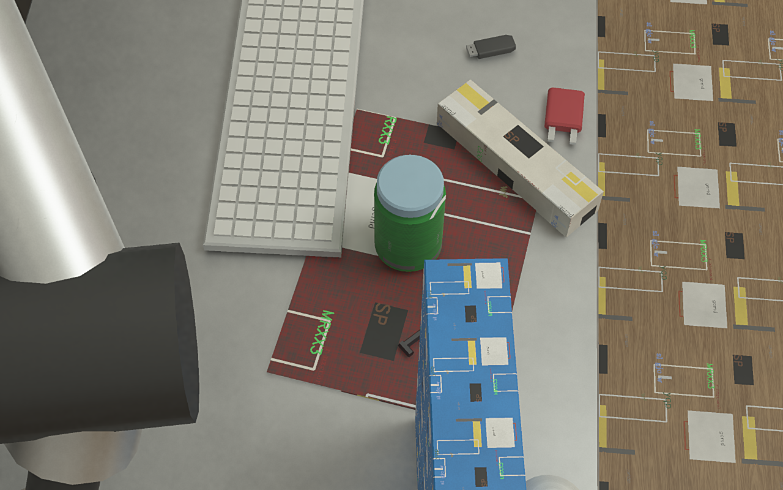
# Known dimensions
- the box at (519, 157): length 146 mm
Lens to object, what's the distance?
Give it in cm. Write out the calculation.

Actual size = 14.6 cm (from the question)
Edge pixels: (448, 95), (589, 218)
Size in the image = sqrt((589 - 448)^2 + (218 - 95)^2) = 187 px
Focal length: about 1240 px
Depth = focal length * actual size / size in the image = 1240 * 14.6 / 187 = 96.8 cm
